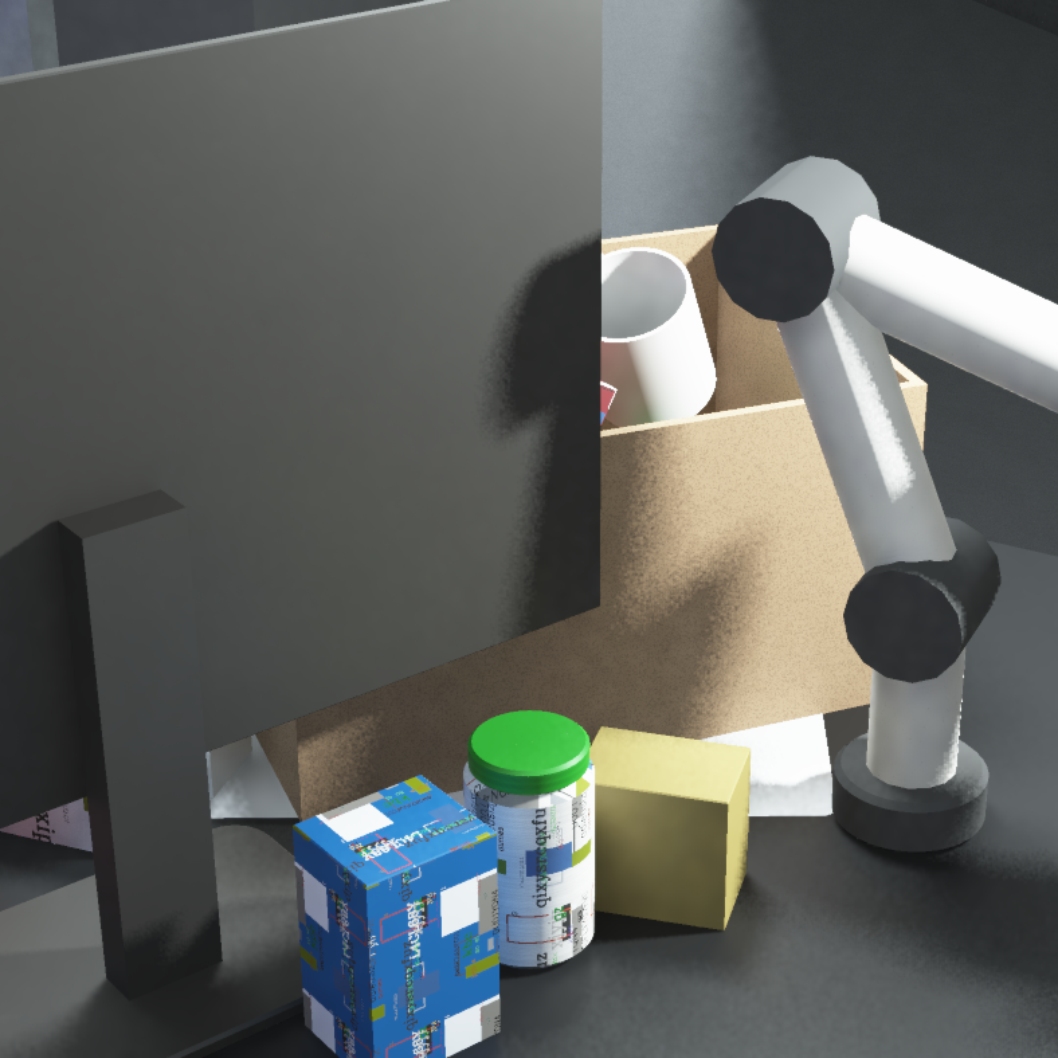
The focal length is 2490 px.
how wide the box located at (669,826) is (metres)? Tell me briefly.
The box located at (669,826) measures 0.09 m across.
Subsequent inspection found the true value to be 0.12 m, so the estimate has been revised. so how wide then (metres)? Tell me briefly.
The box located at (669,826) has a width of 0.12 m.
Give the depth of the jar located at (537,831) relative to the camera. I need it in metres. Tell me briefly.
The depth of the jar located at (537,831) is 1.8 m.
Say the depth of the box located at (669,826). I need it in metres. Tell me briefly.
Relative to the camera, the box located at (669,826) sits at a depth of 1.88 m.
